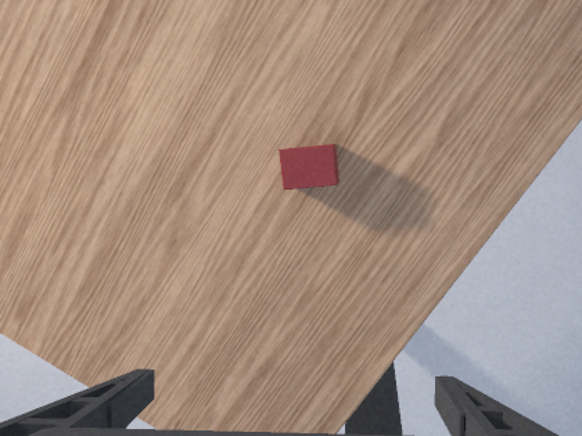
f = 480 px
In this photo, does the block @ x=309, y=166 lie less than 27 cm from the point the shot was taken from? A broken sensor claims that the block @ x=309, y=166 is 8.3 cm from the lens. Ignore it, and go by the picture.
no
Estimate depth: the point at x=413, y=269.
46.9 cm
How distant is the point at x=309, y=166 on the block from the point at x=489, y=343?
110 cm
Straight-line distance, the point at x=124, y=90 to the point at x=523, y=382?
130.1 cm
